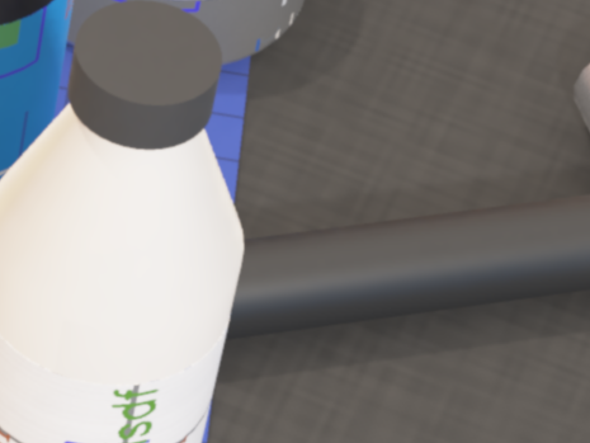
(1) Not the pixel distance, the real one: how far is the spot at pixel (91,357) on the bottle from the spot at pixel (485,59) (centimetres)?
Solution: 27.8
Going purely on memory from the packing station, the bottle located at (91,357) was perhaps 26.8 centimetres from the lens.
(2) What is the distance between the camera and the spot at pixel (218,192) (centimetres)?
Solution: 77.3
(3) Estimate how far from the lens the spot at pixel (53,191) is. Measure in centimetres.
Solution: 76.2
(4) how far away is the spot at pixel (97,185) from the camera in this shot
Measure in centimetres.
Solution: 75.6
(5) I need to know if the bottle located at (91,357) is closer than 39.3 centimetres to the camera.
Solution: No.
